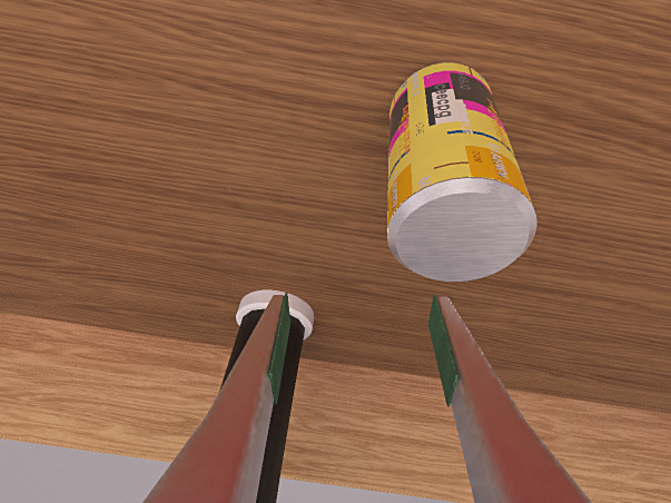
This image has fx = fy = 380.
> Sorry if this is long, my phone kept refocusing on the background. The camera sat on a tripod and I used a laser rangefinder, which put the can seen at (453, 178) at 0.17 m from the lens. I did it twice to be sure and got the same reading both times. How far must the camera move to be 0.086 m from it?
0.084 m
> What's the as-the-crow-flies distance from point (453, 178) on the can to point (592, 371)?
about 0.528 m
